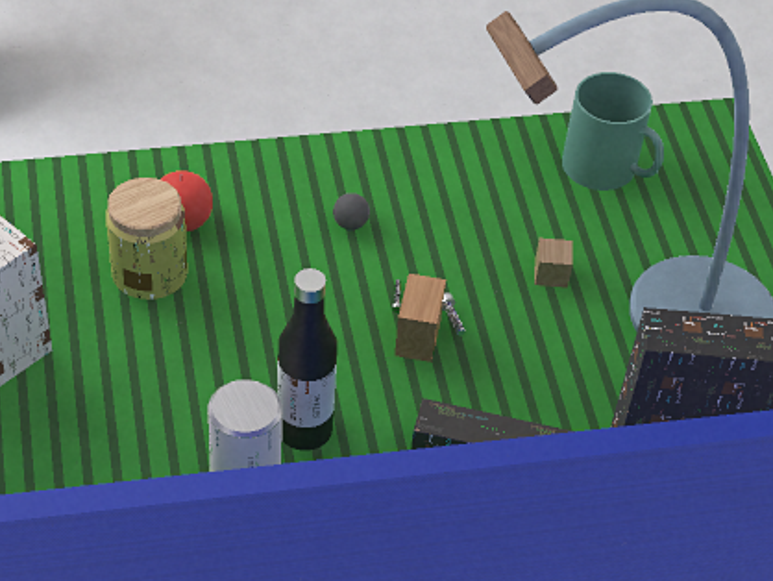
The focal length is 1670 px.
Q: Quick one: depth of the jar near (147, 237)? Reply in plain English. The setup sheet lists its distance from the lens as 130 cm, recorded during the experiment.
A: That's 130 cm.
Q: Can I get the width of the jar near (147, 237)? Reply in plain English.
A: 6 cm wide.
